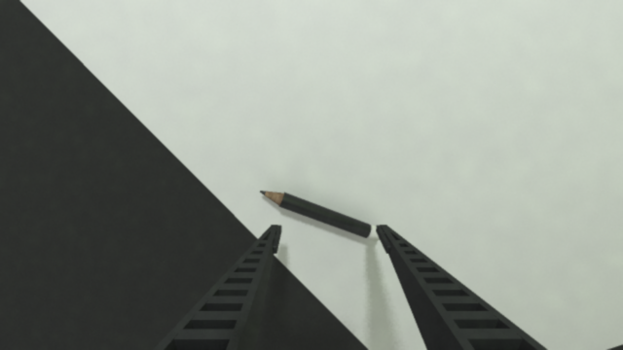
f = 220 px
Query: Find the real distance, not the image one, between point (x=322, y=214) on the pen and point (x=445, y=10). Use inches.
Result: A string stretched from point (x=322, y=214) on the pen to point (x=445, y=10) would measure 5in.
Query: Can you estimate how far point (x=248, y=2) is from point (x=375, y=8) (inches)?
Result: The Euclidean distance from point (x=375, y=8) to point (x=248, y=2) measures 2.5in.
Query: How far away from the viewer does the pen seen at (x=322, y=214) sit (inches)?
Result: The pen seen at (x=322, y=214) is at a depth of 5.7in.
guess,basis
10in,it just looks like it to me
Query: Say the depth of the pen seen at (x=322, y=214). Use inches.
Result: The distance from the camera to the pen seen at (x=322, y=214) is 5.7in.
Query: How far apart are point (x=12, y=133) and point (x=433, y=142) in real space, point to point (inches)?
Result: Point (x=12, y=133) and point (x=433, y=142) are 10in apart.
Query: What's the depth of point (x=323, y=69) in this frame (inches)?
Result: Point (x=323, y=69) sits 4.8in from the camera.
